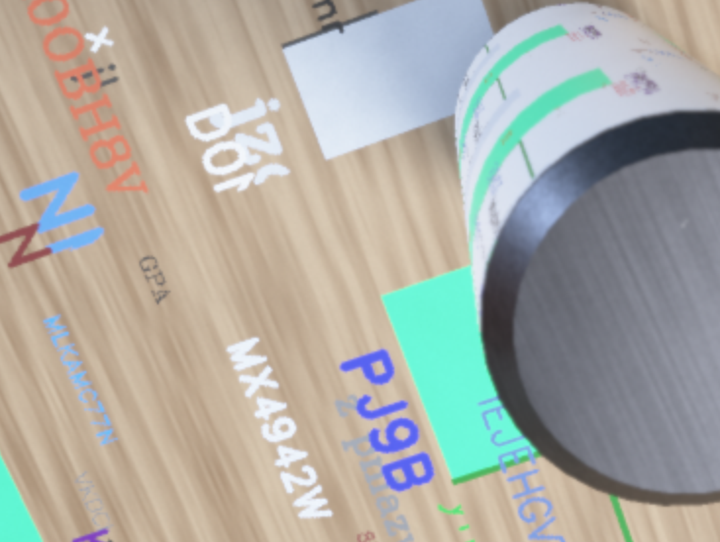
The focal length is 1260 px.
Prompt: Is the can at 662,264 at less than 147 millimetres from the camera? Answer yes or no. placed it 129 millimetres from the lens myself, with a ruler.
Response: yes

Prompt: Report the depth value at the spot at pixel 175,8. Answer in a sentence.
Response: The depth is 237 millimetres.

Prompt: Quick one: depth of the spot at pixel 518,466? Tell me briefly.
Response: Depth: 263 millimetres.

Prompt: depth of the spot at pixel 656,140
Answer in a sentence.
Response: The depth is 126 millimetres.

